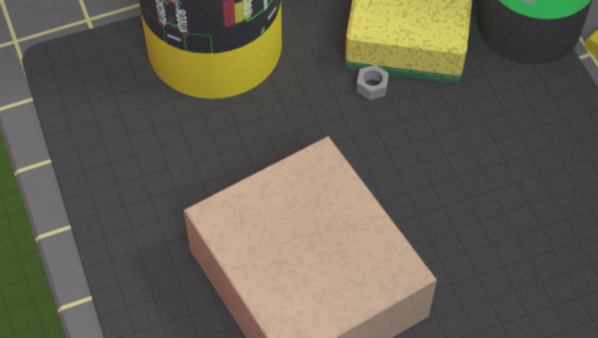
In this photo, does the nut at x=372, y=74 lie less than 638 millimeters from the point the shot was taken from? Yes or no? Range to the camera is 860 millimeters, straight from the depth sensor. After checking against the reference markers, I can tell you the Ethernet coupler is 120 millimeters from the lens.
No

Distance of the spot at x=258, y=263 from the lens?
The camera is 719 millimeters from the spot at x=258, y=263.

